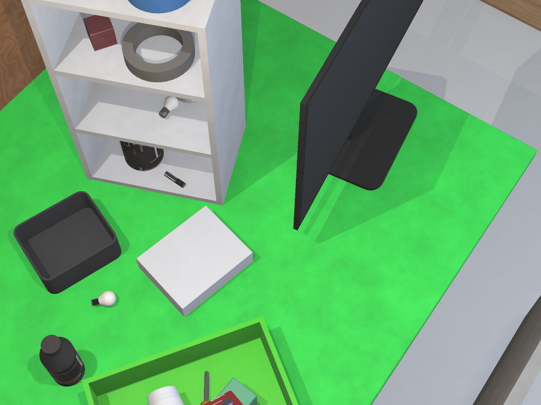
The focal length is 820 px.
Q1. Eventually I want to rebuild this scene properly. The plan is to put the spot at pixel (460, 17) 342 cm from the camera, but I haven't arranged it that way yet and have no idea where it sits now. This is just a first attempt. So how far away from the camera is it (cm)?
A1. 260 cm

